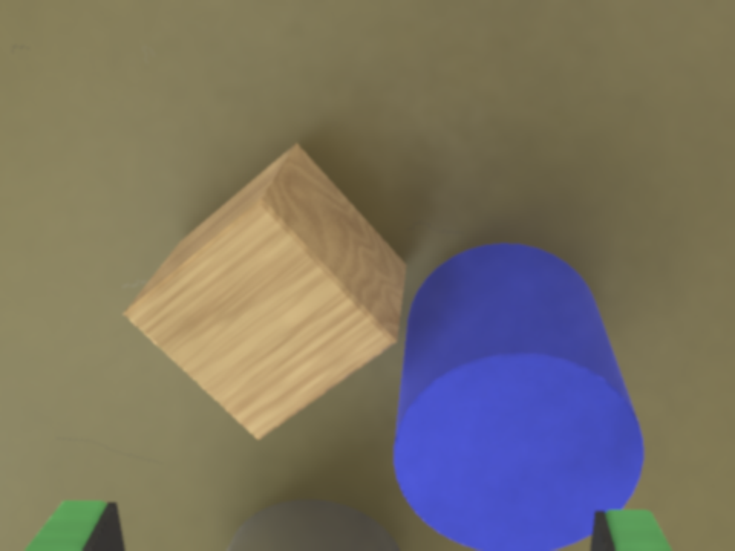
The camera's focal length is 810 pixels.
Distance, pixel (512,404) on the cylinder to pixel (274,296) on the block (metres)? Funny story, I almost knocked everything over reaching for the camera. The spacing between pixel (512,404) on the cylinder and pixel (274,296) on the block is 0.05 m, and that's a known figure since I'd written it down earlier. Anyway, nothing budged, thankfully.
0.05
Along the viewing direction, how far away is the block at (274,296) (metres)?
0.158
